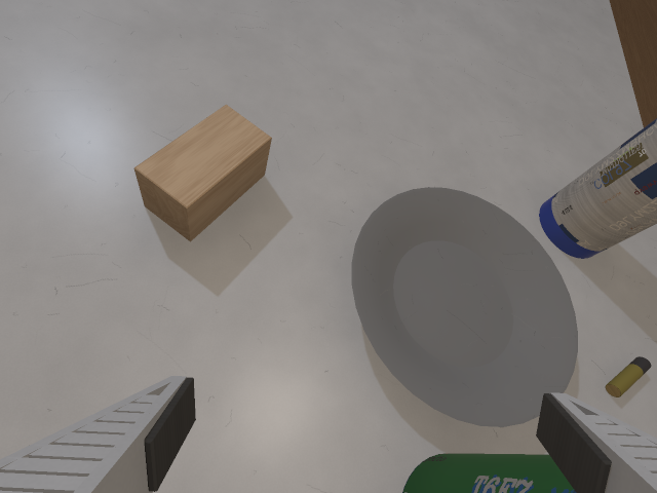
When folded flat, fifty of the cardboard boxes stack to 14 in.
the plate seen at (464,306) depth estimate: 11 in
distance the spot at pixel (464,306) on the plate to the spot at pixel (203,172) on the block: 8 in
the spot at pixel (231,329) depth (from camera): 9 in
